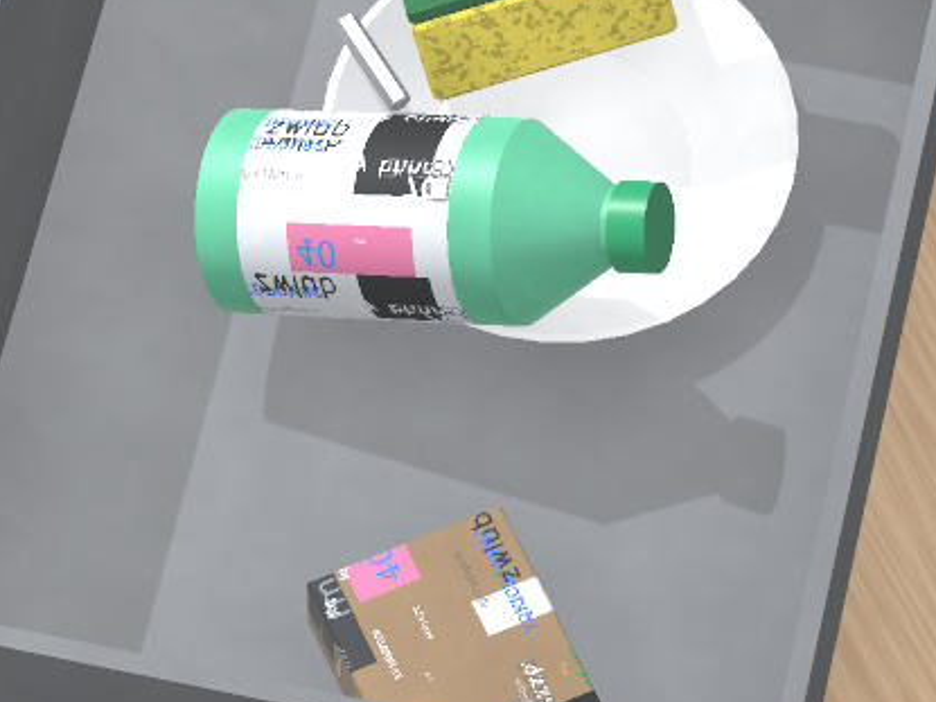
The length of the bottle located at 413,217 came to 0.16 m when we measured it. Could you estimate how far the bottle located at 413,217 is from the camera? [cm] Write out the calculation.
Real size ≈ 16.0 cm (given)
Endpoints: (197, 208), (673, 228)
Apparent size = √((673 - 197)² + (228 - 208)²) = 476 px
Focal length ≈ 6150 px
Depth = focal length × real size / apparent size = 6150 × 16.0 / 476 = 206.7 cm
